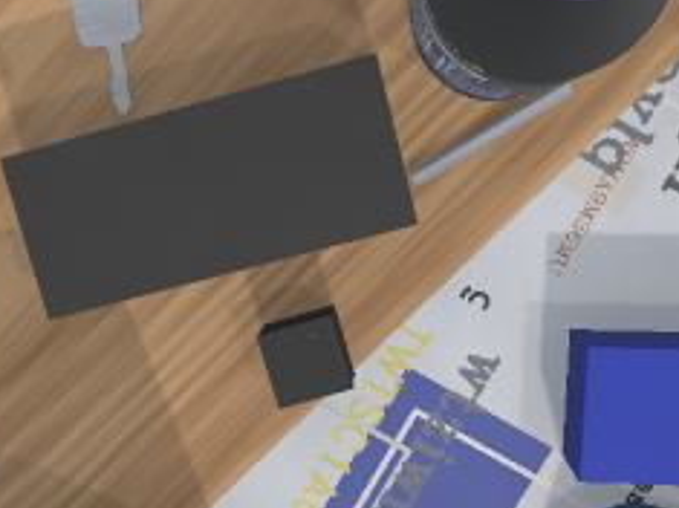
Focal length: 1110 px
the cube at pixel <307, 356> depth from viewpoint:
35.6 cm.
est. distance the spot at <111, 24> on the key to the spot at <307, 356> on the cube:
12.6 cm.
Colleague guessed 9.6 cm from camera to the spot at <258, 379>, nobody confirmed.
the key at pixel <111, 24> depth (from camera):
37 cm.
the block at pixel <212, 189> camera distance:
33.7 cm.
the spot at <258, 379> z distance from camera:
38.3 cm.
